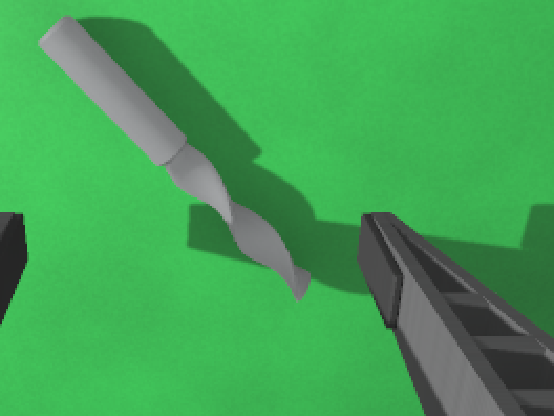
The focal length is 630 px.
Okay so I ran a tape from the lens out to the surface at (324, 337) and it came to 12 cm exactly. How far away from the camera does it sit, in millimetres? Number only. 120
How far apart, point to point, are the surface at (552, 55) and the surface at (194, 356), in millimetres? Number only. 77
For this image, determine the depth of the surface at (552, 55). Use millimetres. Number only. 101
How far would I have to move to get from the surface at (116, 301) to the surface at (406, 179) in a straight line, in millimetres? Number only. 53
